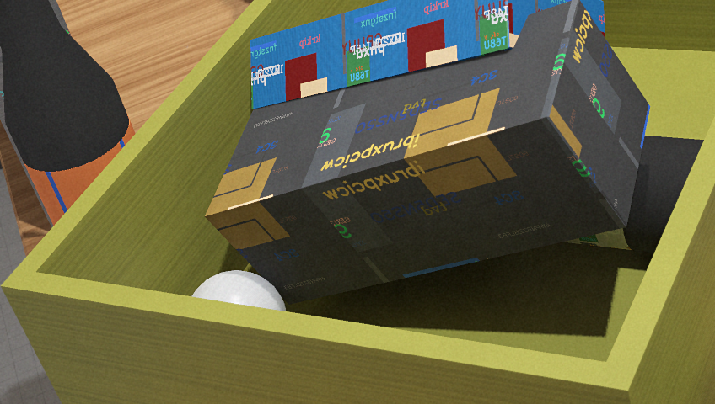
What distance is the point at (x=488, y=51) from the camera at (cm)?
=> approximately 65.5 centimeters
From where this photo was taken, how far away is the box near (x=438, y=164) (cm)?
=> approximately 63.7 centimeters
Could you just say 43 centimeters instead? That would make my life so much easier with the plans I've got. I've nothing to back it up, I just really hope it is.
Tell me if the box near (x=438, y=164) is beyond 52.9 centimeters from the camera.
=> yes
